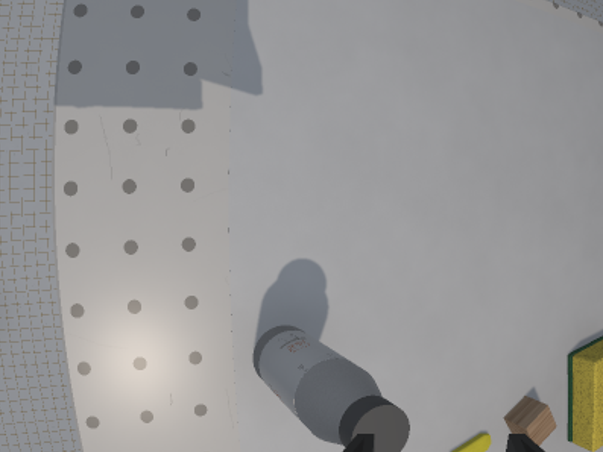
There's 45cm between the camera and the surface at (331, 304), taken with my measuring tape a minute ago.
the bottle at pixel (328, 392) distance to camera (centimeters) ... 30.6
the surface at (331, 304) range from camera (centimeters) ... 45
